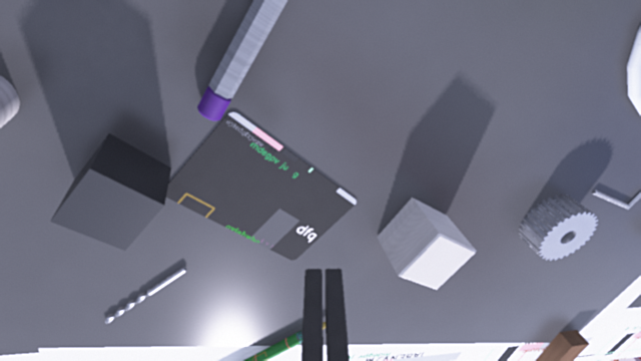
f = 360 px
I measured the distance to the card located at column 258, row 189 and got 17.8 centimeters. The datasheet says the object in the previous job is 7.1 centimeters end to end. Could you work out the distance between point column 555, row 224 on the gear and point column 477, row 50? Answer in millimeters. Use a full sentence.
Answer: The direct distance between point column 555, row 224 on the gear and point column 477, row 50 works out to 132 mm.
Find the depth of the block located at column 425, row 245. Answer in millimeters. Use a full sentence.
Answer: Seen from the camera, the block located at column 425, row 245 lies at a depth of 186 mm.
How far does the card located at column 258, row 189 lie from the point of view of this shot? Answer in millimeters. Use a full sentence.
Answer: Along the camera's viewing axis, the card located at column 258, row 189 is 178 mm out.
